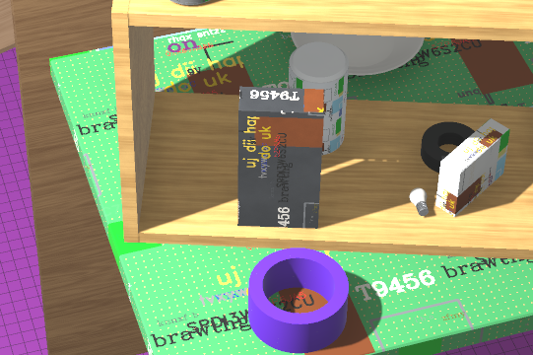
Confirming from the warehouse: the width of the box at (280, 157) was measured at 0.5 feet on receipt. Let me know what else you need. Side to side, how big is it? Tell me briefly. From what you told me, 0.5 feet.
